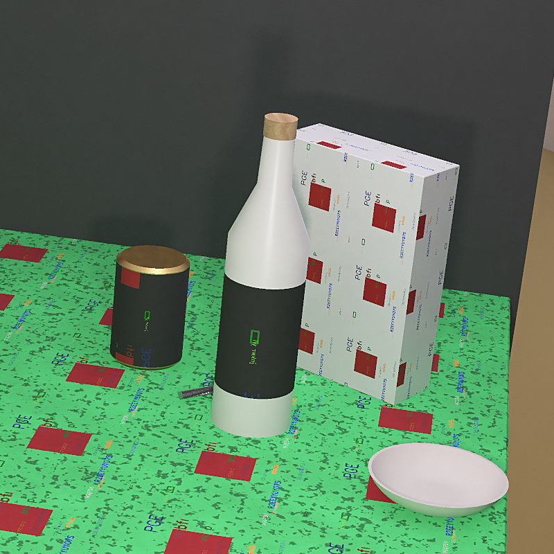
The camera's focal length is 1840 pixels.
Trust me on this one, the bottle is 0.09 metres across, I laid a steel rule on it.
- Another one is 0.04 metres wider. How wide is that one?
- 0.13 metres.
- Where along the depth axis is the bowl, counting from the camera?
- 2 metres.
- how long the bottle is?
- 0.37 metres.
